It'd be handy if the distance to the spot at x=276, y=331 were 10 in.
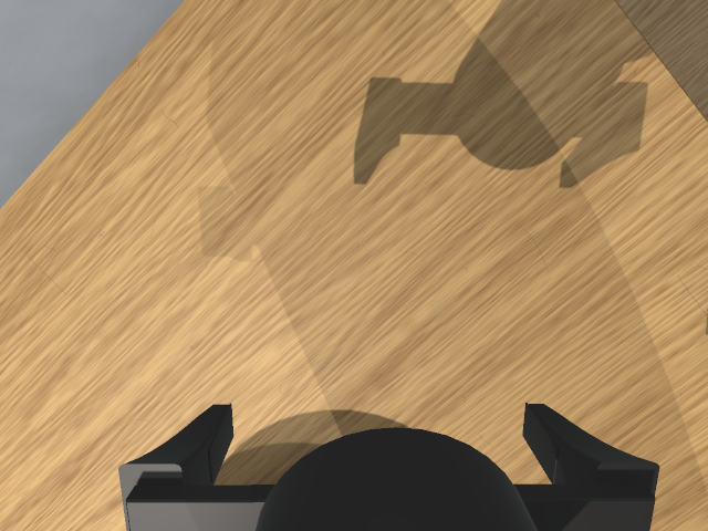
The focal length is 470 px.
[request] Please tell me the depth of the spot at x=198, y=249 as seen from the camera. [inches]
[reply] 11 in.
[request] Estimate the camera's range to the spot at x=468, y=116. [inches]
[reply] 10 in.
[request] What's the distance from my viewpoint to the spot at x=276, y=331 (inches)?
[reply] 11 in.
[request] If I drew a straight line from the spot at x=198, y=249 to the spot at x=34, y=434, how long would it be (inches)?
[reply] 7 in.
